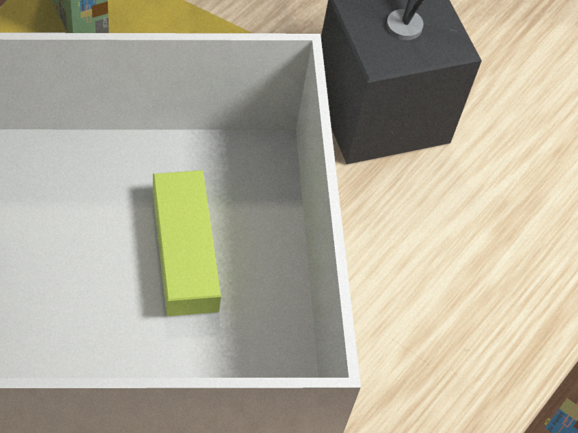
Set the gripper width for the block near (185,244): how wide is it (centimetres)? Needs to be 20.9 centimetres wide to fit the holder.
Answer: Approx. 4.3 centimetres
